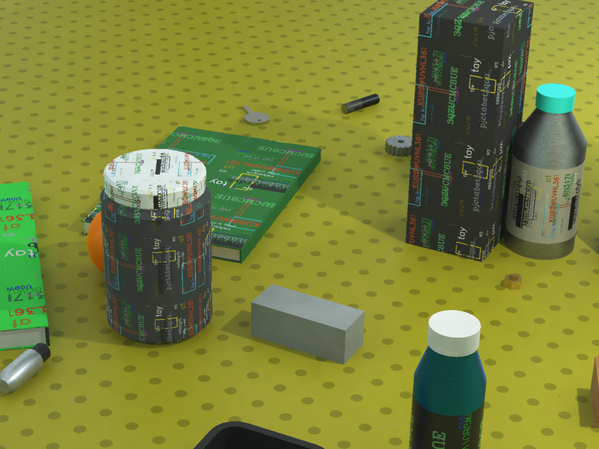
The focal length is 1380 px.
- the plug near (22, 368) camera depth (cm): 93.9
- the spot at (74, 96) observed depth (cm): 140.3
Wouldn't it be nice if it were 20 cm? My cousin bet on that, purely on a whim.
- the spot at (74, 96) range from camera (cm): 140.3
